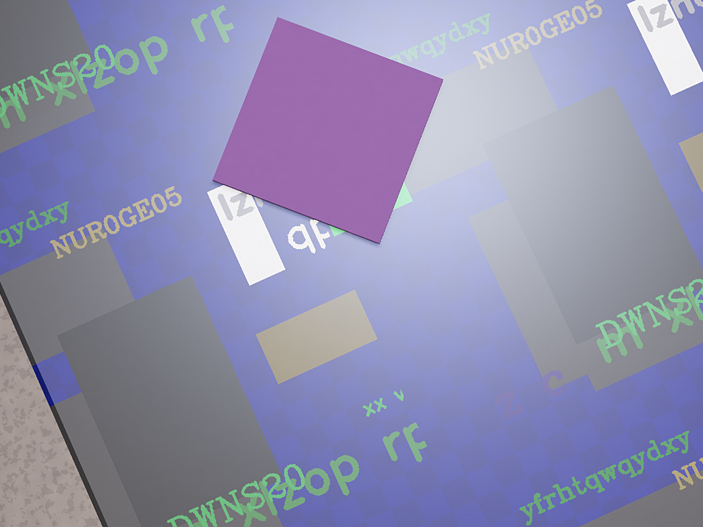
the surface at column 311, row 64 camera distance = 927 mm
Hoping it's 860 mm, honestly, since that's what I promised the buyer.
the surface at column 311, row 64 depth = 927 mm
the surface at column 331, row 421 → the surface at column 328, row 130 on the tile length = 105 mm
